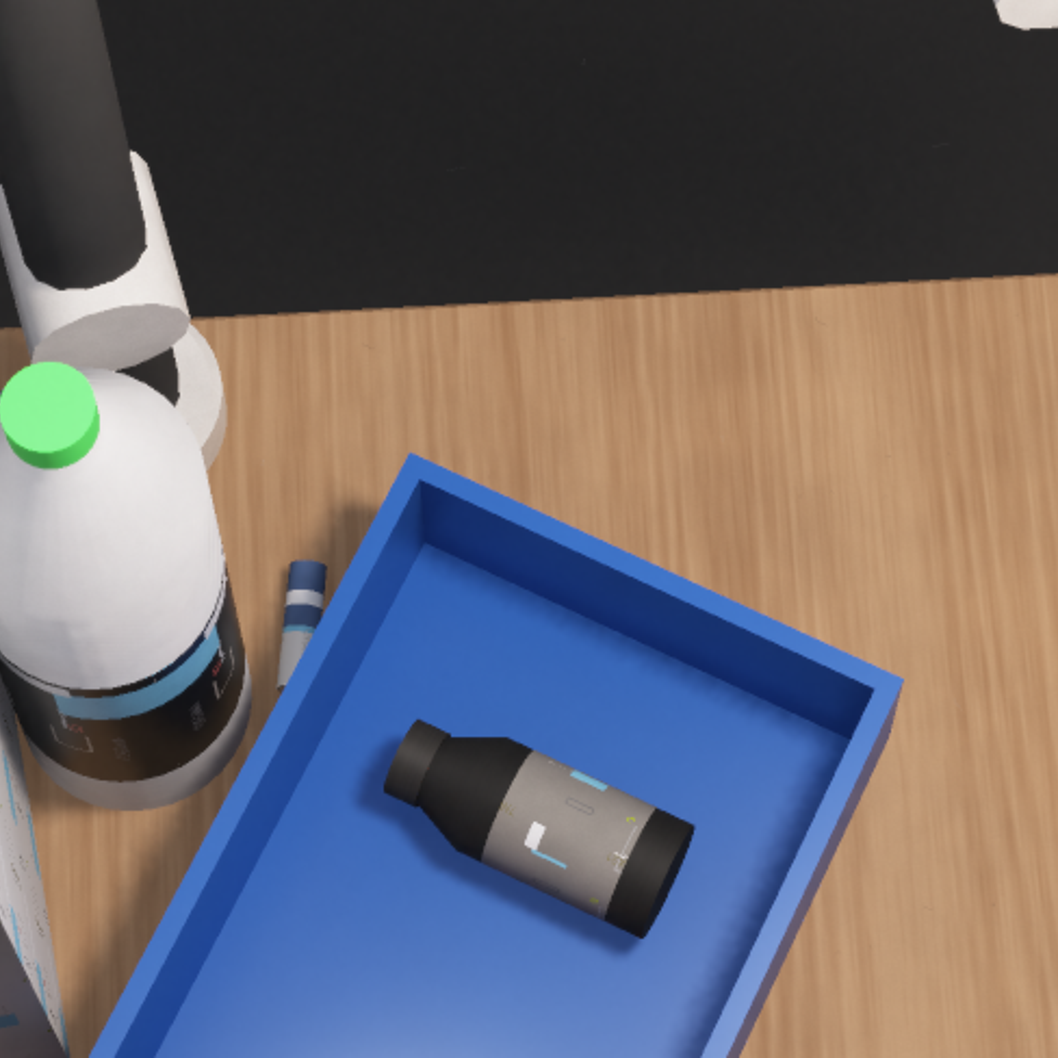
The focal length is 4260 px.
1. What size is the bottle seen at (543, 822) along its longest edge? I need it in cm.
11
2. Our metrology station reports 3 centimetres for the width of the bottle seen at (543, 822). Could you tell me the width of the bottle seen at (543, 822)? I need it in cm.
3
